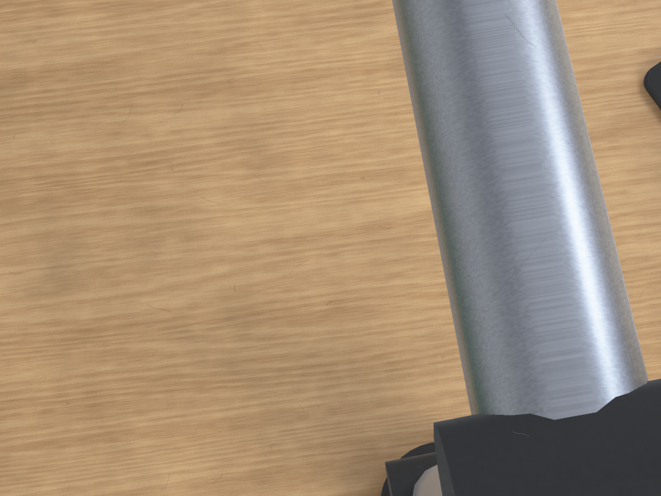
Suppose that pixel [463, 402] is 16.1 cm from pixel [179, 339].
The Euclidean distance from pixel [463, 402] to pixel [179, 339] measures 16.1 cm.
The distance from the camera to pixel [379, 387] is 91.4 cm.
